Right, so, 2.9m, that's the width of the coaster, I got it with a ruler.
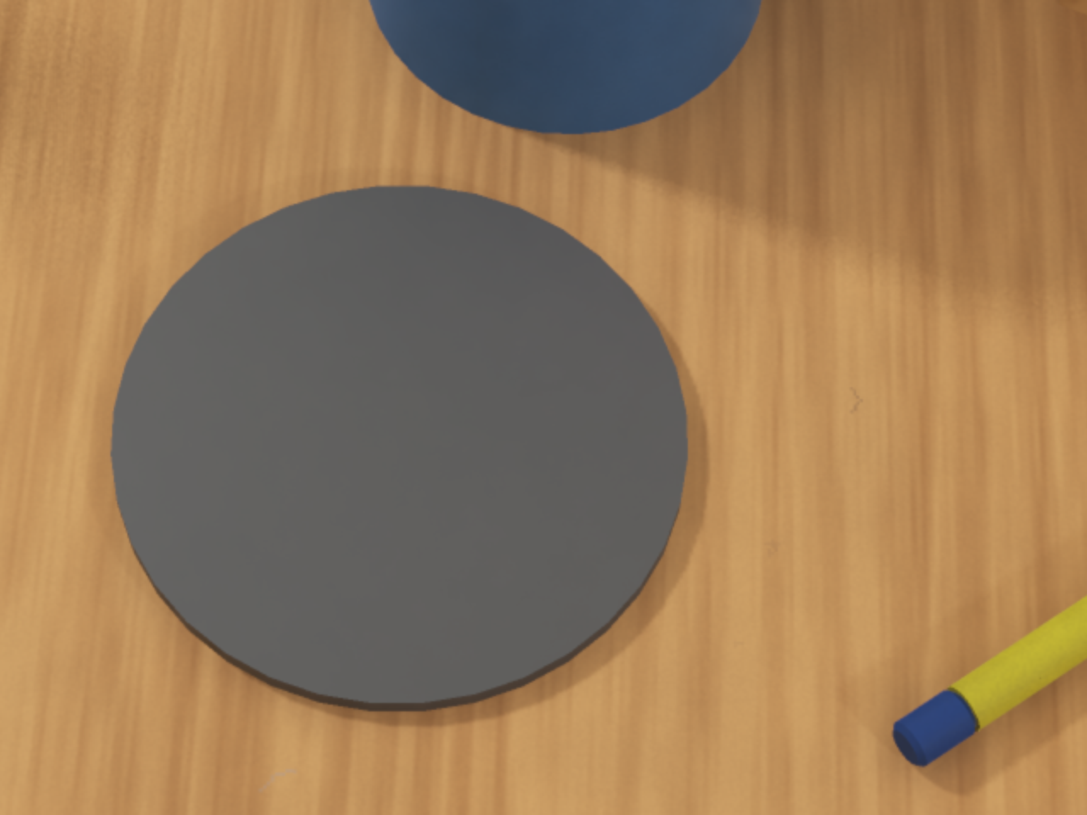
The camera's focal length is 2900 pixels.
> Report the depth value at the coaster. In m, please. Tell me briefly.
Around 0.491m.
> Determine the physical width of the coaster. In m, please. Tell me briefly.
I think there's been a mix-up: it looks like 0.098m, not 2.9m.
